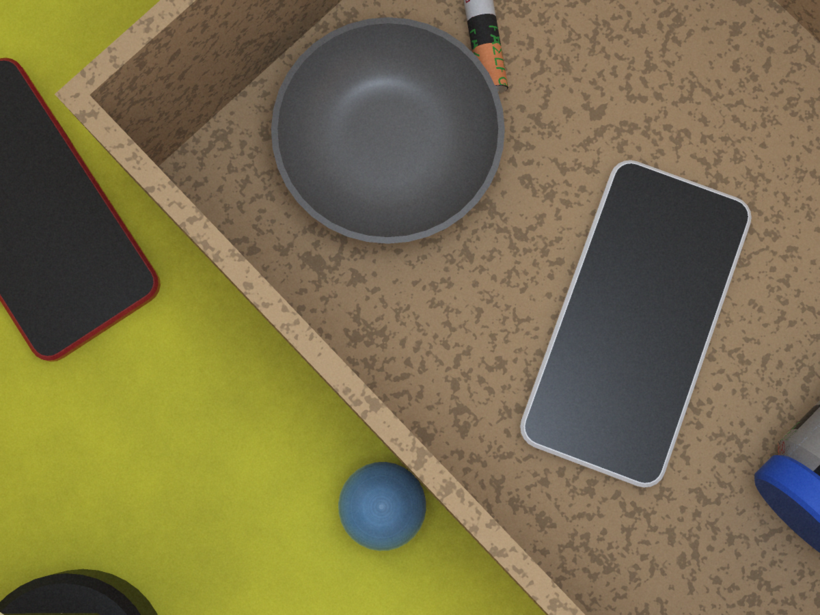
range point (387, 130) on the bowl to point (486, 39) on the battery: 6.4 cm
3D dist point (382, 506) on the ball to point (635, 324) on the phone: 14.8 cm
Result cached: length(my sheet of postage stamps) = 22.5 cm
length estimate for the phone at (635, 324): 14.5 cm
